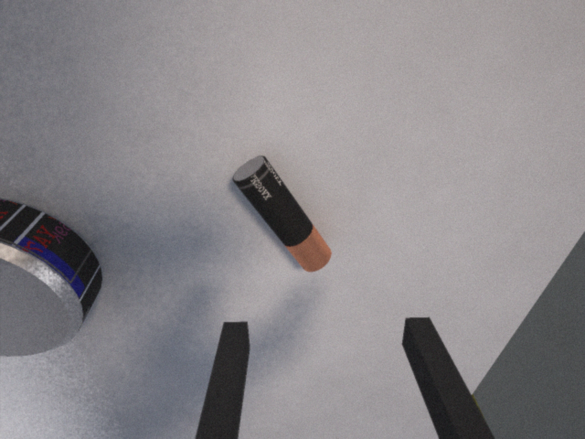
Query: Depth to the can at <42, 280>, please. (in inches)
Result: 6.2 in
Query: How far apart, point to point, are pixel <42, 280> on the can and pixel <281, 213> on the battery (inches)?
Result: 4.4 in
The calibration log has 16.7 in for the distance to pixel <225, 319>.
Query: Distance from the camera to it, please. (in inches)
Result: 16.7 in
